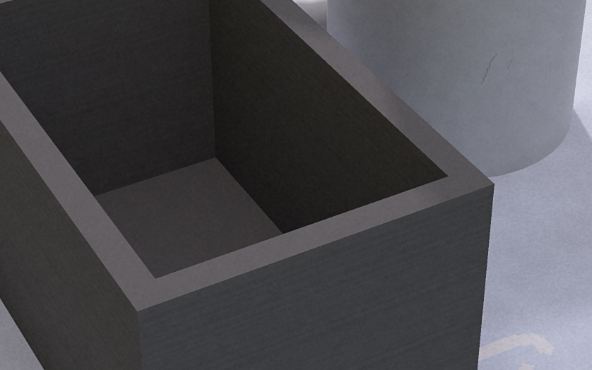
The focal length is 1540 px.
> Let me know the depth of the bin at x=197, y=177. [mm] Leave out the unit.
386
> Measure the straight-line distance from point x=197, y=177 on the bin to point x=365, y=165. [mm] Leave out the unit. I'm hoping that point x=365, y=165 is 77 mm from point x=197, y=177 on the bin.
80
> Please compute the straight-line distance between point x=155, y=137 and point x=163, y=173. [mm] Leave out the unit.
12
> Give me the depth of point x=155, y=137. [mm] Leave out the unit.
380
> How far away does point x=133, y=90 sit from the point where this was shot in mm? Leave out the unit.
369
